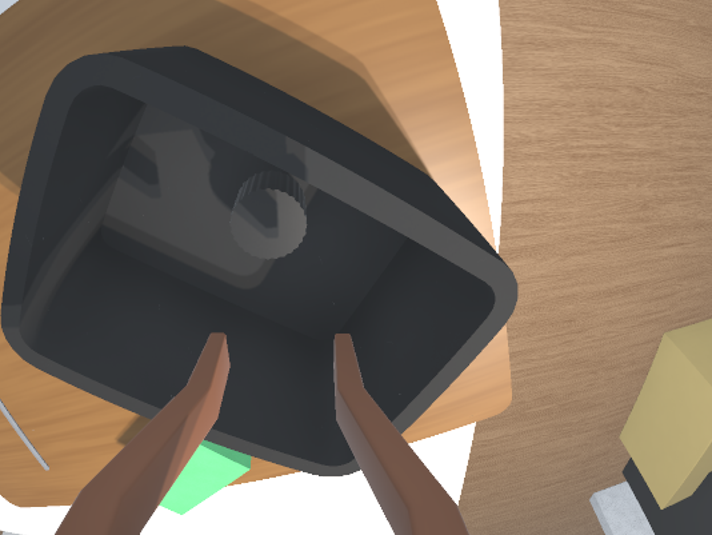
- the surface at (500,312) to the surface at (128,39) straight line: 15 cm.
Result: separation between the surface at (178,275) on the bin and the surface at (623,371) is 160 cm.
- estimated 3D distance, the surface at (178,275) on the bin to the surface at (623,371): 160 cm.
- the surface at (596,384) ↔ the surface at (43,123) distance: 163 cm.
